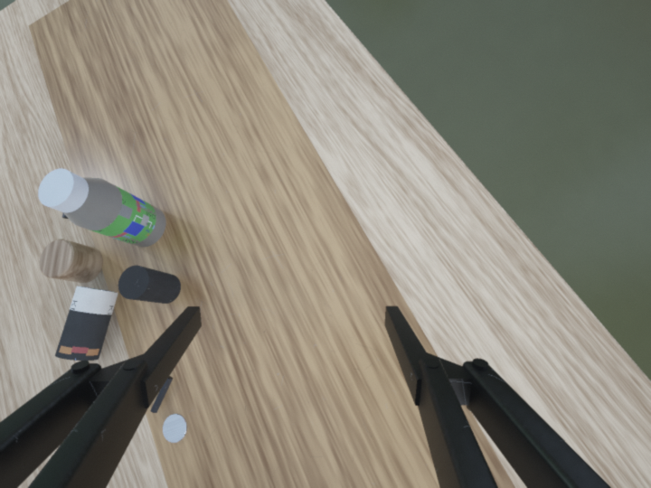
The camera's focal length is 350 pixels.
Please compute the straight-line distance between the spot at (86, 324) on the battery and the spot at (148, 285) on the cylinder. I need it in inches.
As the crow flies, the spot at (86, 324) on the battery to the spot at (148, 285) on the cylinder is 3 inches.
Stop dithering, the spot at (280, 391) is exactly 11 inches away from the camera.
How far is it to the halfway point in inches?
That would be 5.5 inches.
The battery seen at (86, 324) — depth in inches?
The scene depth at the battery seen at (86, 324) is 11.6 inches.
